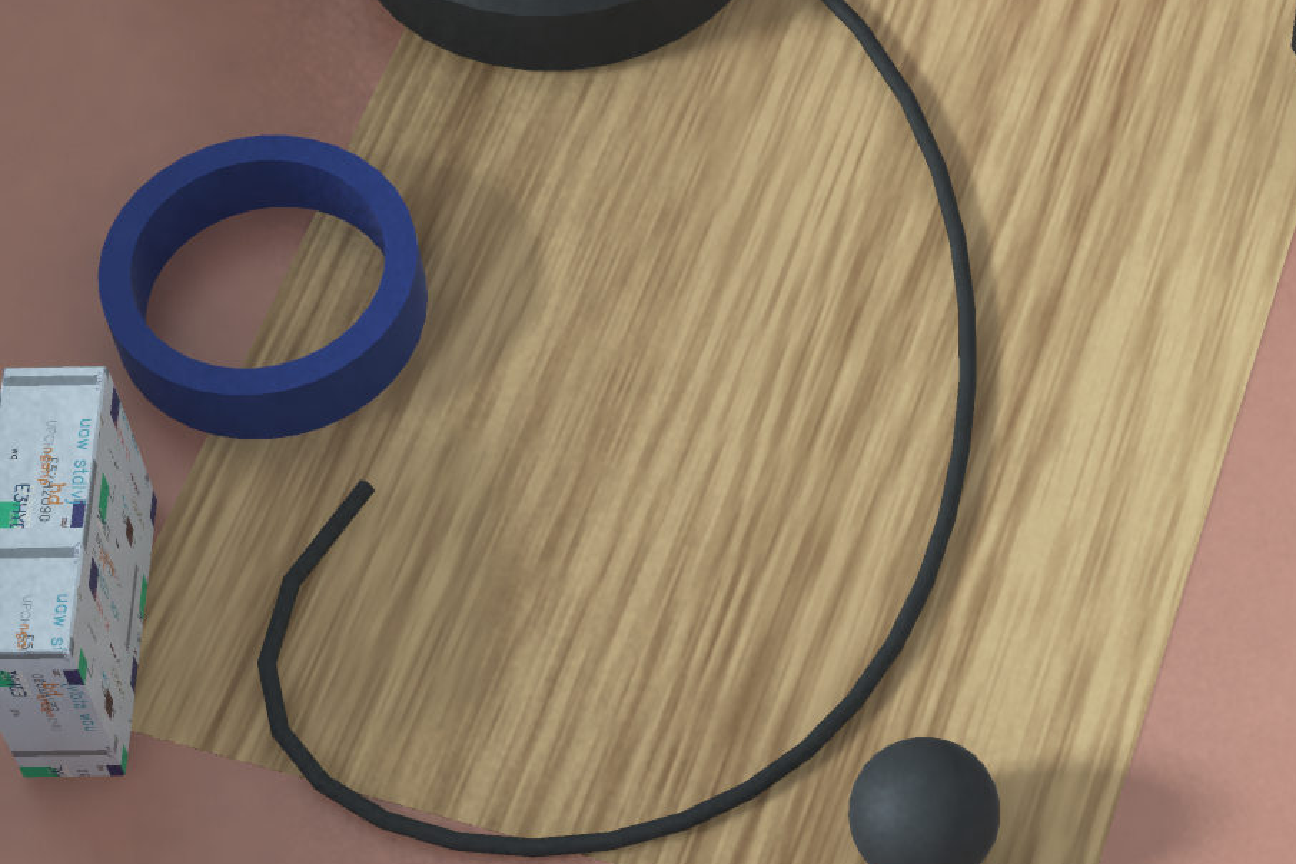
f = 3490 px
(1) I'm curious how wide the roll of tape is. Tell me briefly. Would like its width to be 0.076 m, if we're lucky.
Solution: Roughly 0.093 m.
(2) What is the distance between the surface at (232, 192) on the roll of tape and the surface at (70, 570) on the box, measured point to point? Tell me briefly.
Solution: Looks like 0.181 m.
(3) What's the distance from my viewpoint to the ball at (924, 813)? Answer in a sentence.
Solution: That's 0.928 m.
